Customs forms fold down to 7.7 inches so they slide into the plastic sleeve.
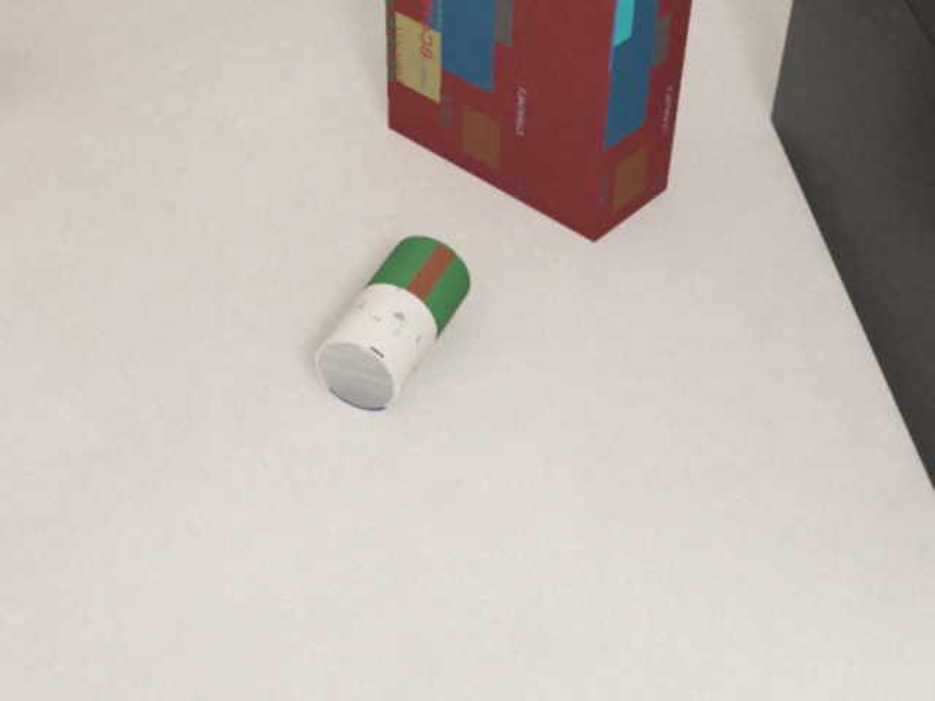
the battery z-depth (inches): 16.3
